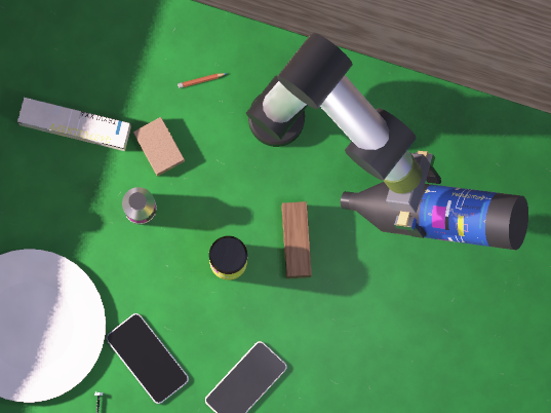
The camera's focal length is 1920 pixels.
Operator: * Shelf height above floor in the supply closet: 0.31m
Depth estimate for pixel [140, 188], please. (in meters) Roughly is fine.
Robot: 3.3m
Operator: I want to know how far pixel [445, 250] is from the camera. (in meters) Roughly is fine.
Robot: 3.4m
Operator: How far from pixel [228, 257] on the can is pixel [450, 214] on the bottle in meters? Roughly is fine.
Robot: 0.4m
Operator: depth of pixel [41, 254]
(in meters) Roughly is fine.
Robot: 3.4m
